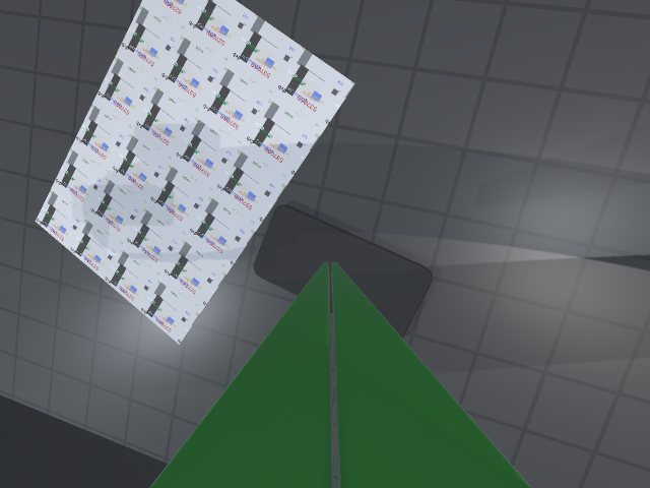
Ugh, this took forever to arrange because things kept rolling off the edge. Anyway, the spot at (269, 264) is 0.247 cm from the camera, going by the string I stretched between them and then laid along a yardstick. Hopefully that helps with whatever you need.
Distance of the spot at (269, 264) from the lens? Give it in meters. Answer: It looks closer to 0.247 m, so I'd double-check that 0.247 cm.
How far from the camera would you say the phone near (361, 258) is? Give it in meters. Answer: approximately 0.232 m
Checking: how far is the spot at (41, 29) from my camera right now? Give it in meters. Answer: approximately 0.276 m
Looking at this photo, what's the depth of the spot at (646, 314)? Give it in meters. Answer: approximately 0.206 m
